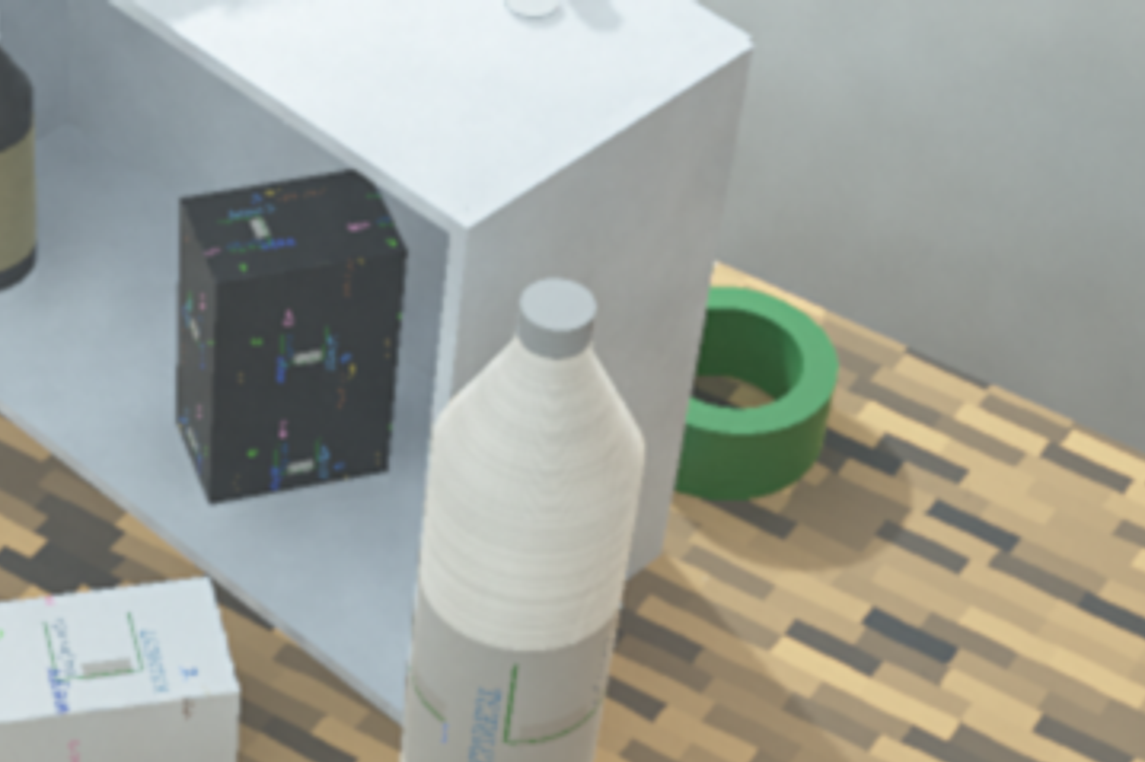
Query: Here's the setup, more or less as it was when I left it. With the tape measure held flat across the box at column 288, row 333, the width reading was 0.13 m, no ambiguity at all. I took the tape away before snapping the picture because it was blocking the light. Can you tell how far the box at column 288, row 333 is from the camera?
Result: 1.91 m
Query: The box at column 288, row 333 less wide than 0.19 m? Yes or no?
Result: yes
